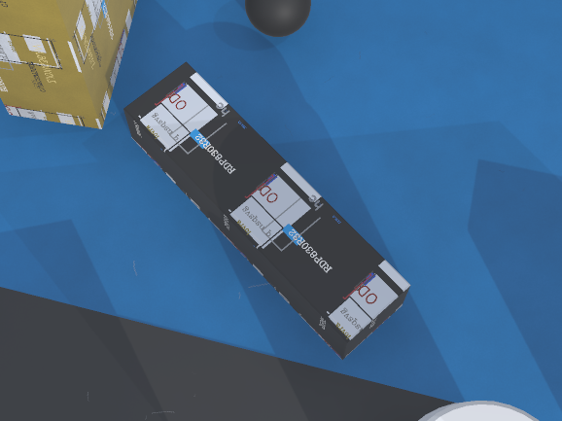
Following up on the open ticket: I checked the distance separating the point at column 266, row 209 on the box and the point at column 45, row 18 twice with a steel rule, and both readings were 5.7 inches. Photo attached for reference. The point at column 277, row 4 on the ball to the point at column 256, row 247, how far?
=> 5.9 inches.
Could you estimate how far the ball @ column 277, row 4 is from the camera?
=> 21.3 inches.
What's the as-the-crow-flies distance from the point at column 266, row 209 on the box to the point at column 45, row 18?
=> 5.7 inches.
